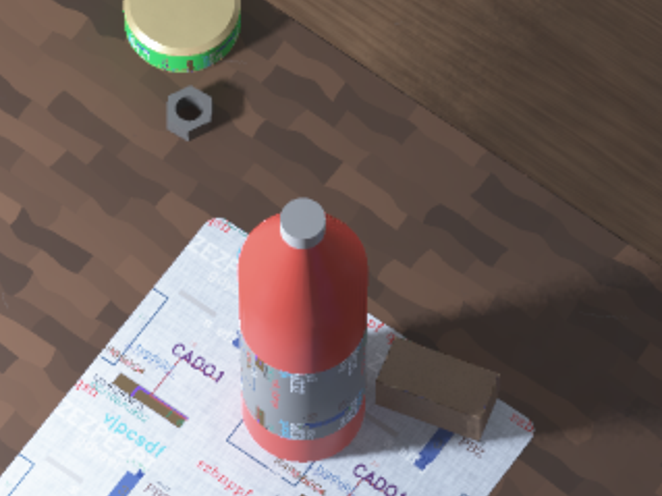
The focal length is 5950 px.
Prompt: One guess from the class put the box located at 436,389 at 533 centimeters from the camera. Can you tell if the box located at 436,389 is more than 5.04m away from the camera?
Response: no

